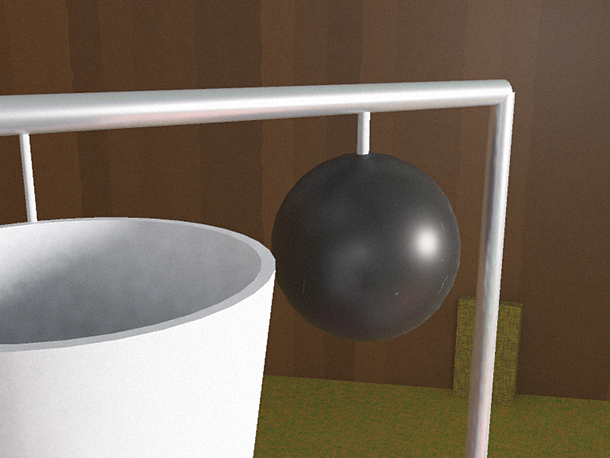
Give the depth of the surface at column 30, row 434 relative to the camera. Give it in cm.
about 12.1 centimeters

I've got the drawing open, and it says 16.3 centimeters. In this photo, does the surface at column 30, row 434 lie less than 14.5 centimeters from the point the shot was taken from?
no

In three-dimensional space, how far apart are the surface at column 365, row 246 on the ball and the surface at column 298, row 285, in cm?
about 3.8 centimeters

